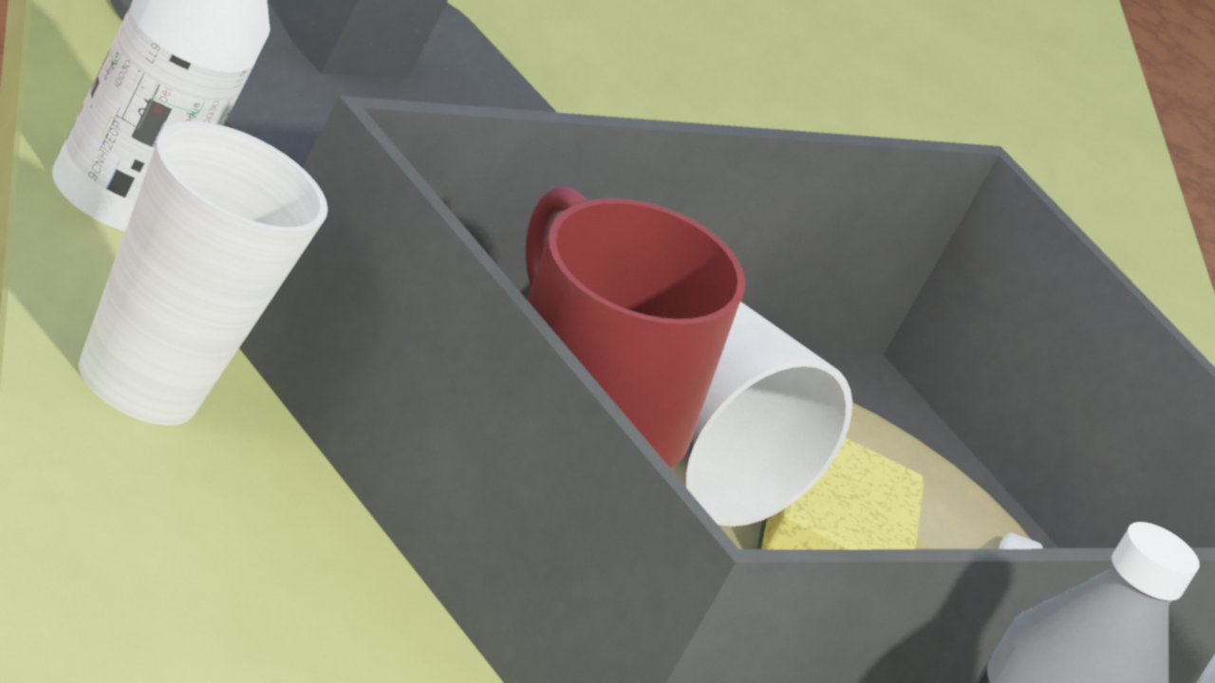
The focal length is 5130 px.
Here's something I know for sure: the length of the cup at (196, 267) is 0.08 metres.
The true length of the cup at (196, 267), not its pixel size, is 0.08 metres.
